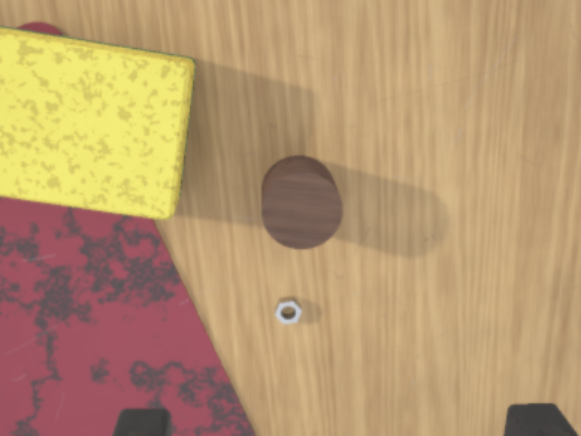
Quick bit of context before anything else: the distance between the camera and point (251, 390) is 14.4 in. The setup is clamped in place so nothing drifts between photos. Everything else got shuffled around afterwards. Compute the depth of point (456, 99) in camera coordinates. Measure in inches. Roughly 12.3 in
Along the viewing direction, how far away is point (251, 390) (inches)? 14.4 in
